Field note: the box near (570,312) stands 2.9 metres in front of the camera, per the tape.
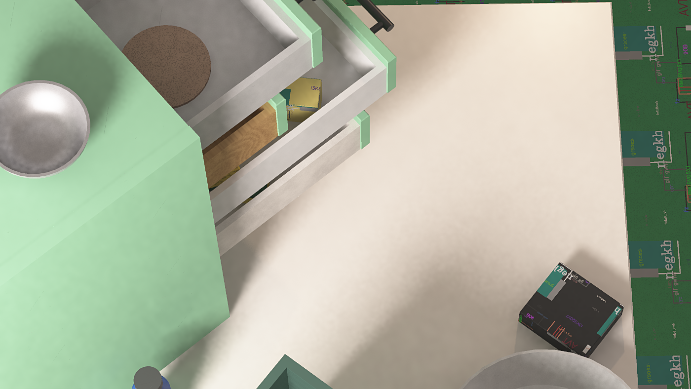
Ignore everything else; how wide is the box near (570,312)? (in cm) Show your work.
Depth = 290.0 cm (given)
Edges: (537, 290), (604, 337)
Span in pixels = sqrt((604 - 537)^2 + (337 - 290)^2) = 82 px
Focal length ≈ 2170 px
Actual span = depth * span in pixels / focal length = 290.0 * 82 / 2170 = 11.0 cm
